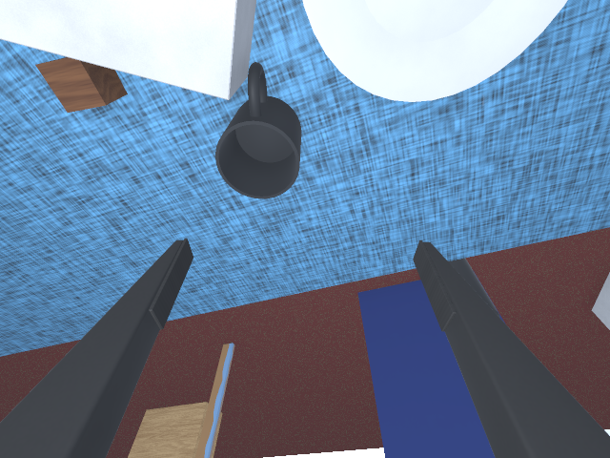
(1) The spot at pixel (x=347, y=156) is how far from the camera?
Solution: 0.336 meters
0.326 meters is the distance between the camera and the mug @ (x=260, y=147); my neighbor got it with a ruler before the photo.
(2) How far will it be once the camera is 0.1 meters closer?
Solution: 0.226 meters
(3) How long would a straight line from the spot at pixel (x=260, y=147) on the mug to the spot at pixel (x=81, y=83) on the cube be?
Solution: 0.169 meters
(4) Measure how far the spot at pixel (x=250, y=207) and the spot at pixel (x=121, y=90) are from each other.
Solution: 0.185 meters
